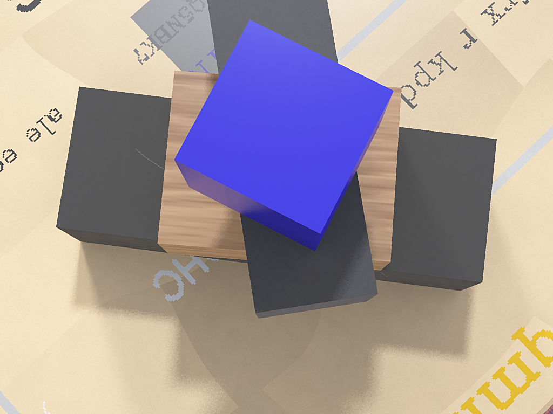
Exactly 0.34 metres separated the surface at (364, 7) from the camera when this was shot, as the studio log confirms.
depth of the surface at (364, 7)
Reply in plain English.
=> You said it's 0.34 metres.
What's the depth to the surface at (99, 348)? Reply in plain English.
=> The depth is 0.323 metres.
